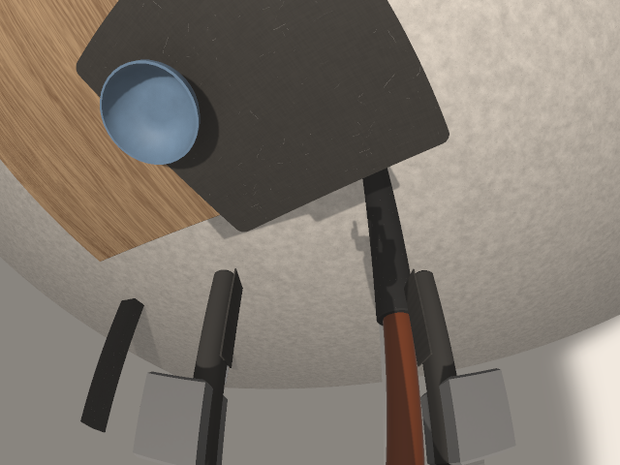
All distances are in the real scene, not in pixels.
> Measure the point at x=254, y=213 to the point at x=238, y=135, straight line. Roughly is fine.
5 in.
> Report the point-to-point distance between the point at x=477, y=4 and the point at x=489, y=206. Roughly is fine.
42 in.
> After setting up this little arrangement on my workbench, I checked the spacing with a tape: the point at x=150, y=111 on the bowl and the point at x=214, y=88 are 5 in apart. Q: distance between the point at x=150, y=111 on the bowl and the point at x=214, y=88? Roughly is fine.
5 in.
